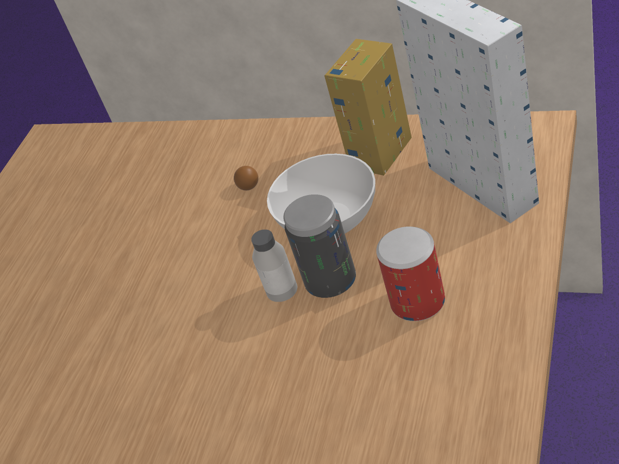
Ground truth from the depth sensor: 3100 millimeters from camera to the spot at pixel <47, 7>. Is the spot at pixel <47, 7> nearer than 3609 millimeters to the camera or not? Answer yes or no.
Yes
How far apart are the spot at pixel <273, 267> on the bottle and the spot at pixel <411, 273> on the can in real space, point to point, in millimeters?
168
